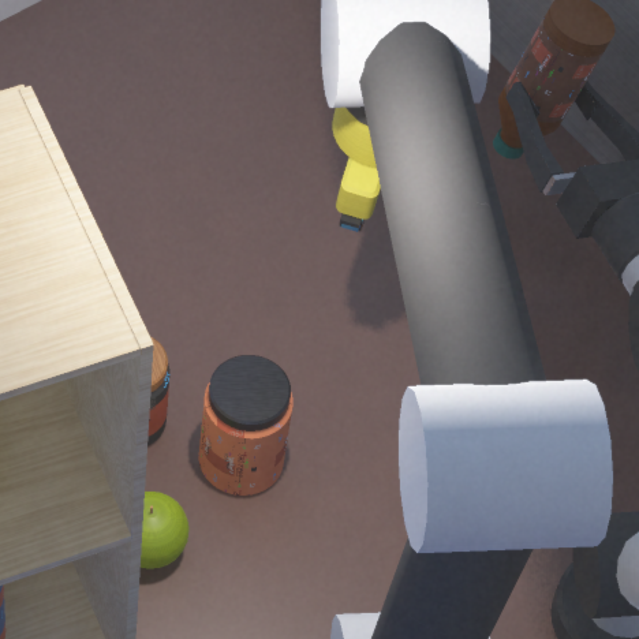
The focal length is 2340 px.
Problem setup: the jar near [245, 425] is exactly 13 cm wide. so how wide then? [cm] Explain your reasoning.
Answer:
Actual span ≈ 13.0 cm (as stated)
There's nothing to calculate: the width is 13.0 cm.
